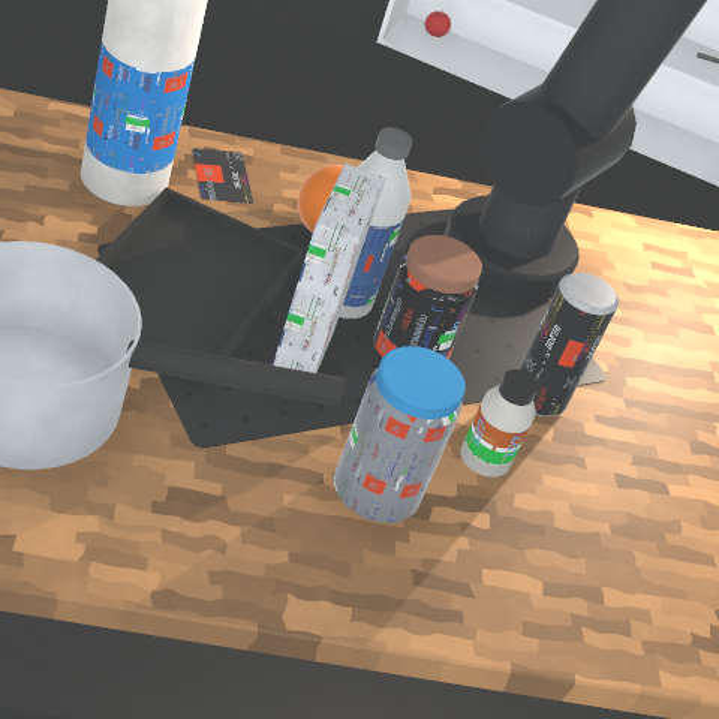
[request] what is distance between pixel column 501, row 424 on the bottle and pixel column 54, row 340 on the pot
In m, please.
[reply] roughly 0.387 m
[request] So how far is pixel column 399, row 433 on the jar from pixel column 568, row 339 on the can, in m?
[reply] roughly 0.227 m
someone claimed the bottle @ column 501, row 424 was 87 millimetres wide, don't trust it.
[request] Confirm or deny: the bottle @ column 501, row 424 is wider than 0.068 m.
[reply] no
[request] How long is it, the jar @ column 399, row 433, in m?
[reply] roughly 0.148 m
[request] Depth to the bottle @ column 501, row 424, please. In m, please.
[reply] roughly 1.195 m
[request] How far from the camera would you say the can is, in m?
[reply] roughly 1.237 m
